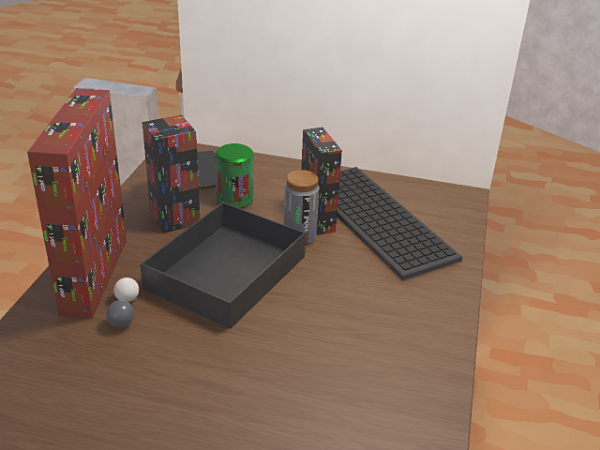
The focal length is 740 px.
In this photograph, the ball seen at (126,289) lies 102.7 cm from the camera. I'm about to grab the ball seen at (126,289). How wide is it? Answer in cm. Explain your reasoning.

Depth = 102.7 cm (from the question)
Endpoints: (114, 286), (138, 291)
Size in the image = √((138 − 114)² + (291 − 286)²) = 25 px
Physical size = depth × size in the image / focal length = 102.7 × 25 / 740 = 3.5 cm
